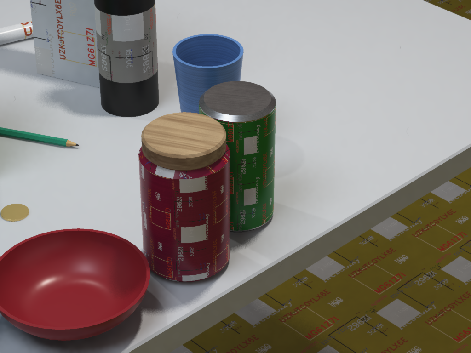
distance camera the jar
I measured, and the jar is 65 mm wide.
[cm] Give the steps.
Actual span = 6.5 cm (as stated)
Opposite edges: (140, 197), (229, 196)
Span in the image = √((229 - 140)² + (197 - 196)²) = 89 px
Focal length ≈ 1290 px
Depth = focal length × actual span / span in the image = 1290 × 6.5 / 89 = 94.2 cm
